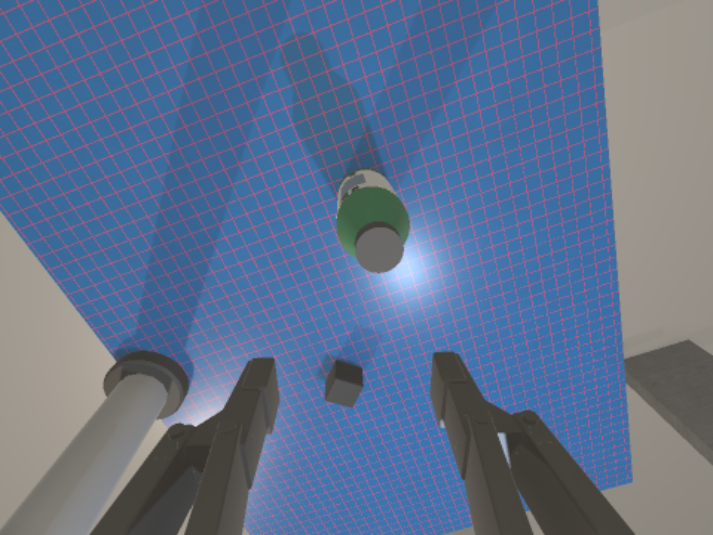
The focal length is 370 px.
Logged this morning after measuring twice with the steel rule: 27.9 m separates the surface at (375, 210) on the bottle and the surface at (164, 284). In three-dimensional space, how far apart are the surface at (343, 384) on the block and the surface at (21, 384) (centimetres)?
174.6cm.

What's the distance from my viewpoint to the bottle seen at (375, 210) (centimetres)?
24.5cm.

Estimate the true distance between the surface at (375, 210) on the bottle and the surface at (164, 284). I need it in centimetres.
27.9 m can't be right. It looks like about 27.9cm.

